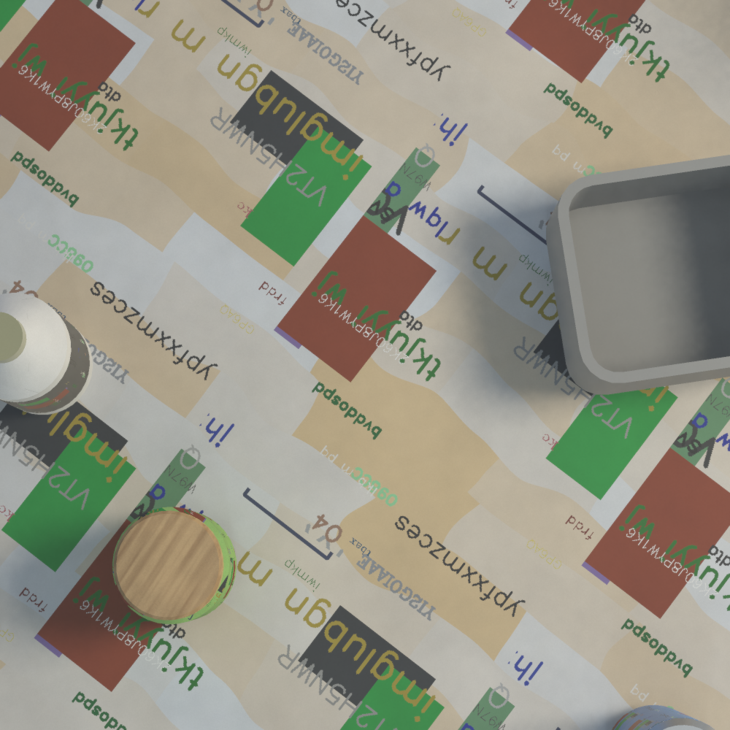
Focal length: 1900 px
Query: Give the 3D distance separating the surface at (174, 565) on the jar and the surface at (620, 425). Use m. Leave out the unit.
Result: 0.33
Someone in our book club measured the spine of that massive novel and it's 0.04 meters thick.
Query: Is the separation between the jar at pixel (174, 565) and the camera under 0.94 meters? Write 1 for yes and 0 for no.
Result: 0
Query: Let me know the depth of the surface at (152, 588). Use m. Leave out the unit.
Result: 1.2
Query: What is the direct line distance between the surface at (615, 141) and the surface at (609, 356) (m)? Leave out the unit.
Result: 0.15
